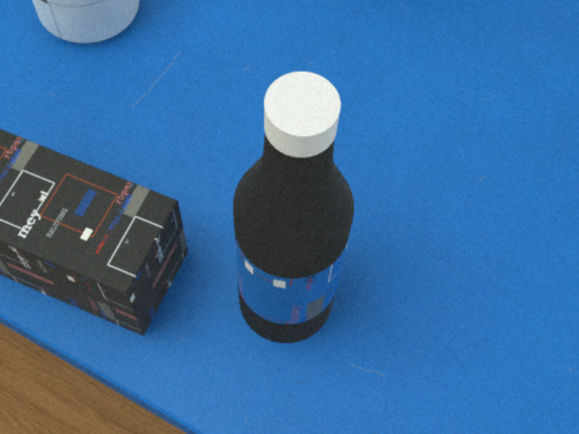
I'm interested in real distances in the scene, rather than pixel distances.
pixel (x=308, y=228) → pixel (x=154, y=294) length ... 16 cm
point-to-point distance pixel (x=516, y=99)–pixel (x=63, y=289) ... 34.5 cm
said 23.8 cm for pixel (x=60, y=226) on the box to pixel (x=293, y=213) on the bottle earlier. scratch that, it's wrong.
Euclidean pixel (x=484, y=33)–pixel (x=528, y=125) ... 8.5 cm
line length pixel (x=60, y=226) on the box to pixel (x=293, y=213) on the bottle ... 15.9 cm
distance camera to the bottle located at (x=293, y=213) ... 37.4 cm
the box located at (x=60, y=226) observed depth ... 46.6 cm
